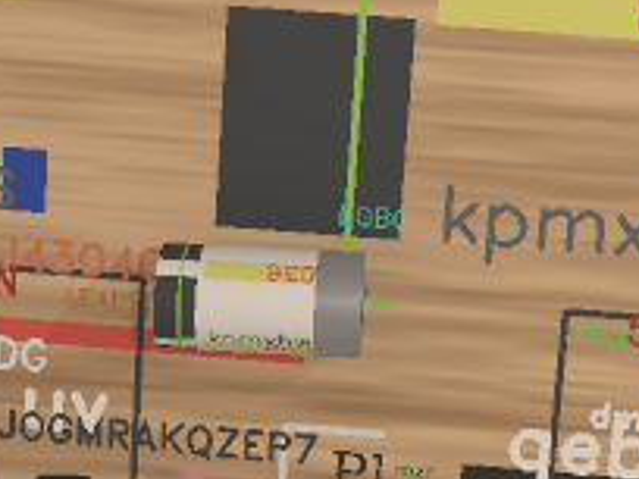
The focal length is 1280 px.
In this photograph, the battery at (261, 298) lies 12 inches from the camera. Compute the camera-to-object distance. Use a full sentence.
The depth at the battery at (261, 298) is 12 inches.
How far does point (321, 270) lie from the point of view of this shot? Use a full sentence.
The z-distance from the camera to point (321, 270) is 12.1 inches.
